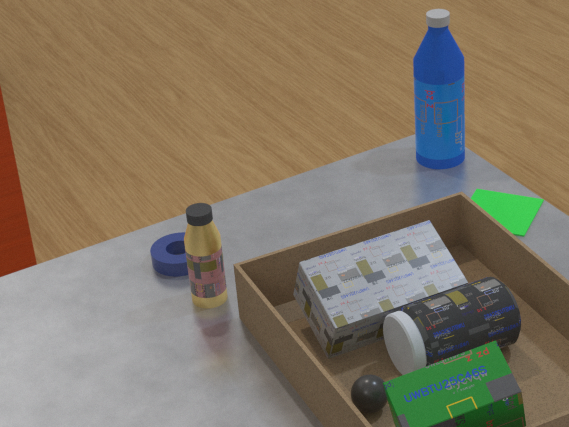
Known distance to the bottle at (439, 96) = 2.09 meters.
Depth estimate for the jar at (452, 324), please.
1.68 meters.

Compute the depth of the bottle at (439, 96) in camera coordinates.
2.09 meters.

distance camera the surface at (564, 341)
1.76 meters.

